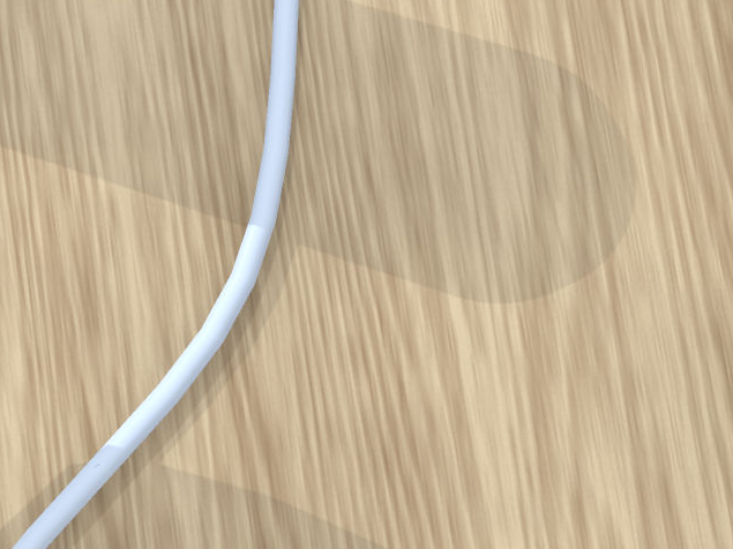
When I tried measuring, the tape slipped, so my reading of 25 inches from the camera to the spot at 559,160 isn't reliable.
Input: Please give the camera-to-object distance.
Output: 22.4 inches
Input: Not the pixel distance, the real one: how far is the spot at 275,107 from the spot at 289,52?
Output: 0.5 inches
